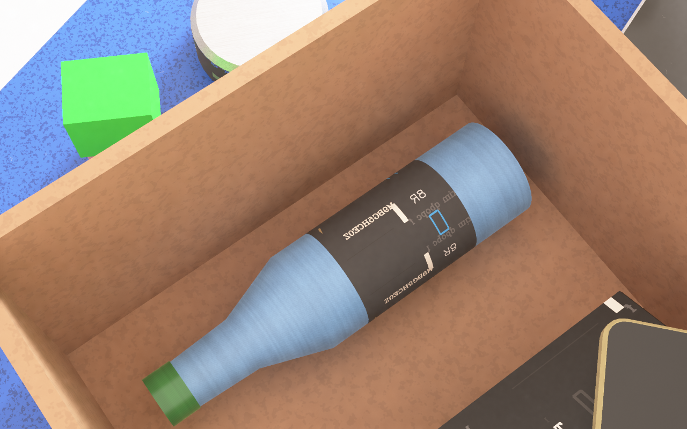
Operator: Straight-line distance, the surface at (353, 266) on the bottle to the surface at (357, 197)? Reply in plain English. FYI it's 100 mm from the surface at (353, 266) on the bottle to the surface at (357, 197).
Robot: 100 mm
